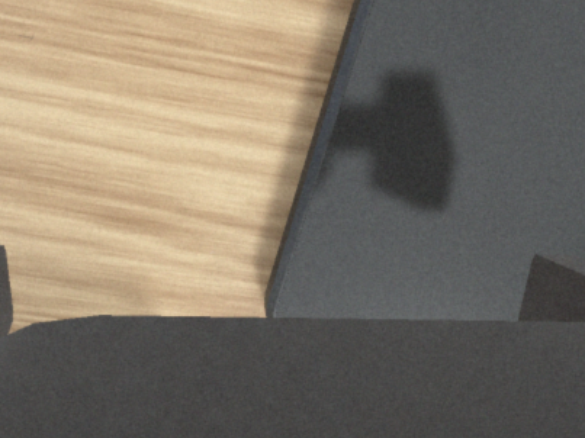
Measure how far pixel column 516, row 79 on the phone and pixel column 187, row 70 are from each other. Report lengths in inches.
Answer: 2.5 inches
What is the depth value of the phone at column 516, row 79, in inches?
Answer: 5 inches
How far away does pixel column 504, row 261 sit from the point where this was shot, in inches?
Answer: 5.7 inches
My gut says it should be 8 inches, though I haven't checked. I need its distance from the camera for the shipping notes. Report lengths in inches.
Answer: 5.7 inches
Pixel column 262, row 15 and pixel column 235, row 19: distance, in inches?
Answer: 0.2 inches
